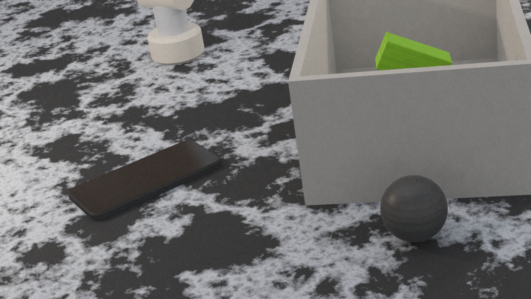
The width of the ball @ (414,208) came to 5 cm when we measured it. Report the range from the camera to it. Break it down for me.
Physical span = 5.0 cm (given)
Endpoints: (383, 220), (445, 196)
Apparent span = sqrt((445 - 383)**2 + (220 - 196)**2) = 66 px
Focal length ~ 900 px
Depth = focal length * physical span / apparent span = 900 * 5.0 / 66 = 68.2 cm
